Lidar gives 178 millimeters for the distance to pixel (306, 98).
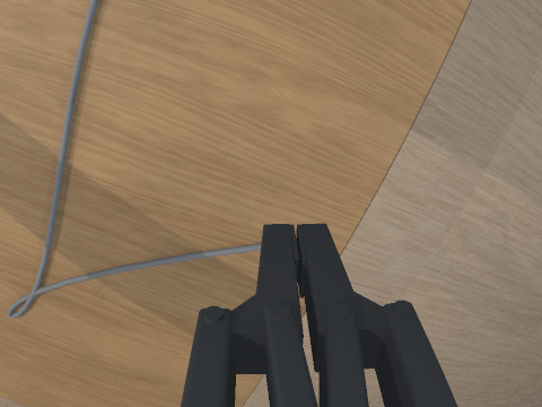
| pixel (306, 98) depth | 178 millimeters |
